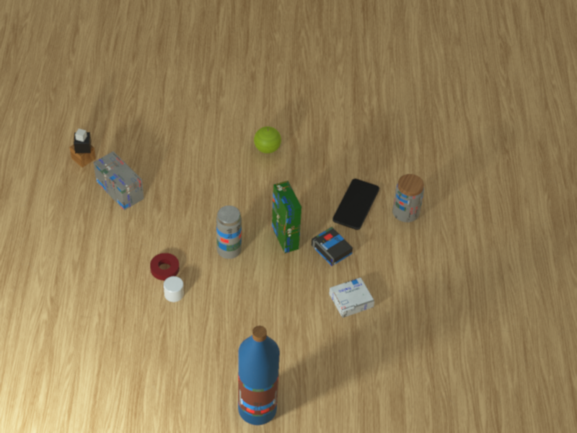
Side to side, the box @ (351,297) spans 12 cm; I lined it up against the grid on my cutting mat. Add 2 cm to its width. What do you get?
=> 14 cm.
